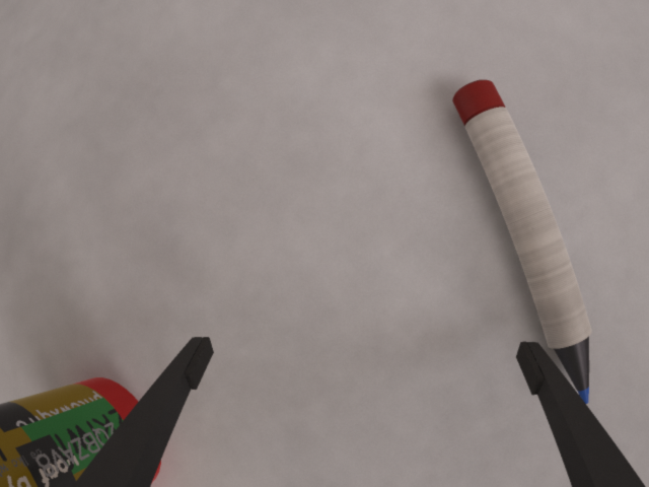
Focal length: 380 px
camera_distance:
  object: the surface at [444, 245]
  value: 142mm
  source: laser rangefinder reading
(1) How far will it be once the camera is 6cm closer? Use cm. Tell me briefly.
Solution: That comes to 8.2cm.
